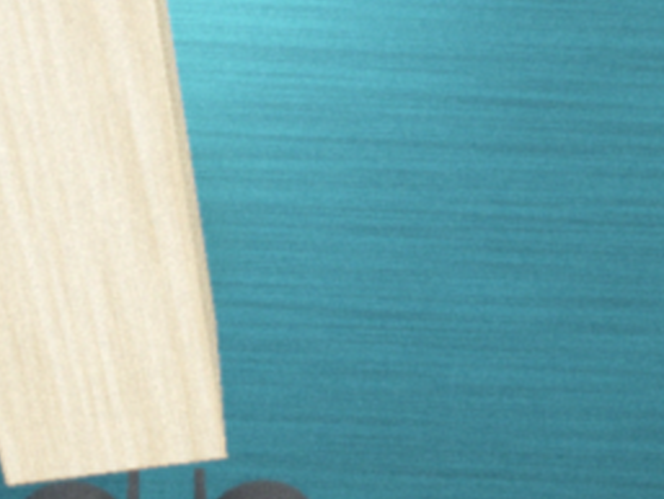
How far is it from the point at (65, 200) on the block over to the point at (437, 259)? 11 centimeters
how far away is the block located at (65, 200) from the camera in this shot 16.6 centimeters
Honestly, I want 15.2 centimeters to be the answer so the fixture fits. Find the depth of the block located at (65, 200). 16.6 centimeters
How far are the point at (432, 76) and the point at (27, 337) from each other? 11 centimeters
